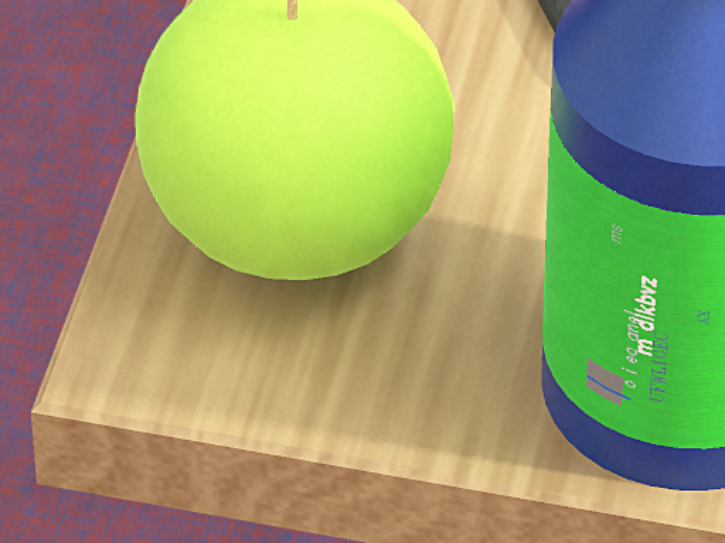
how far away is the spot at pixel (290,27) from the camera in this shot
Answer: 106.1 cm
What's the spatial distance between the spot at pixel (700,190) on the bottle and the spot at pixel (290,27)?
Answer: 12.5 cm
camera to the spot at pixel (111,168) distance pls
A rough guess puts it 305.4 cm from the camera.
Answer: 207.6 cm
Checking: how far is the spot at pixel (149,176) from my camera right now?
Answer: 108 cm
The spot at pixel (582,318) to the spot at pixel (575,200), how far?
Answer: 3.6 cm
